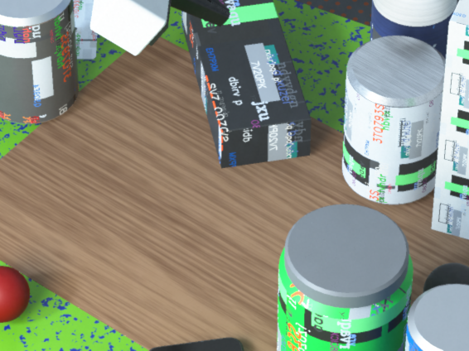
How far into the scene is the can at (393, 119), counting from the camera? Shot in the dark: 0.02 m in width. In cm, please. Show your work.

Real size ~ 6.8 cm
Edges: (345, 115), (439, 124)
Apparent size = sqrt((439 - 345)**2 + (124 - 115)**2) = 94 px
Focal length ~ 2350 px
Distance = focal length * real size / apparent size = 2350 * 6.8 / 94 = 170.0 cm
